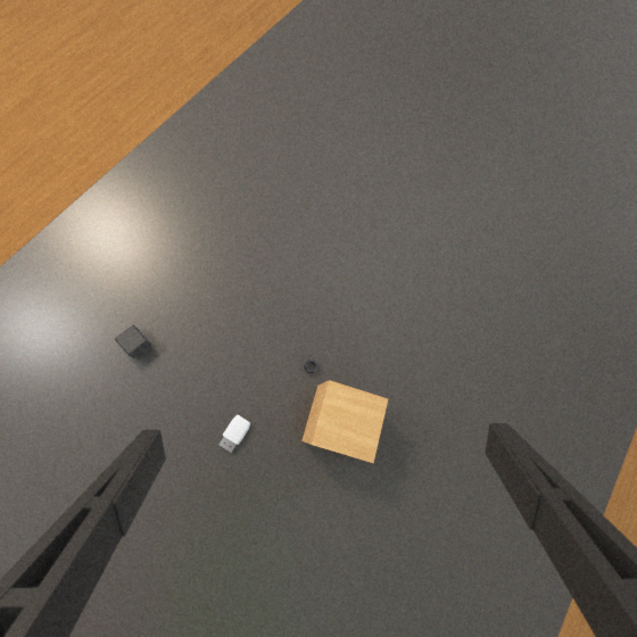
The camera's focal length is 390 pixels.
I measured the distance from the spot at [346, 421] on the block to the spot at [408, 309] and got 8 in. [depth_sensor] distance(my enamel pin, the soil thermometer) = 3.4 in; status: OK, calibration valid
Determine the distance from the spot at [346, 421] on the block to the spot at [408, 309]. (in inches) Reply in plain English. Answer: The vector from the spot at [346, 421] on the block to the spot at [408, 309] has a length of 8 in.
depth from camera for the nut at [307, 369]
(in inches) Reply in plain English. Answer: The depth at the nut at [307, 369] is 19.6 in.
